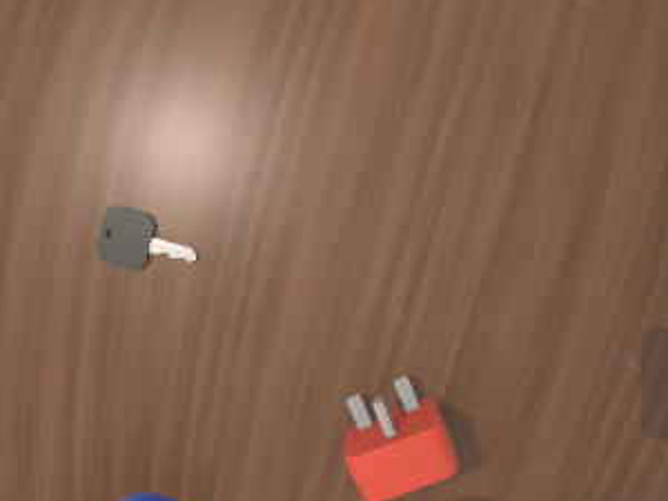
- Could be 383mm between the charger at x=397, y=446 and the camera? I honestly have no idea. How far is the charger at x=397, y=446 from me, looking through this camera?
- 196mm.
